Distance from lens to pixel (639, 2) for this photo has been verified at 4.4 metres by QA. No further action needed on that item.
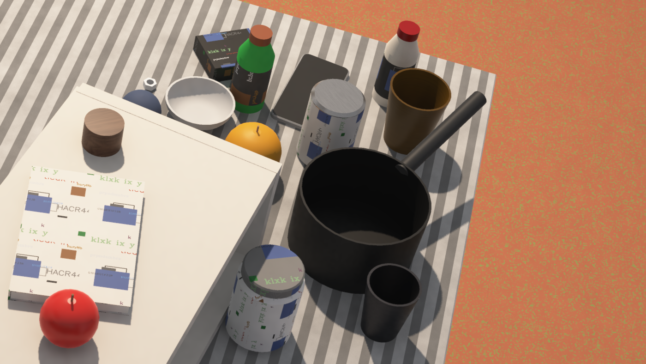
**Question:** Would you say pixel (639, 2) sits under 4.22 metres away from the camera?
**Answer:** No

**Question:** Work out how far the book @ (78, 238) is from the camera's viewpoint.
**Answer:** ~1.85 metres

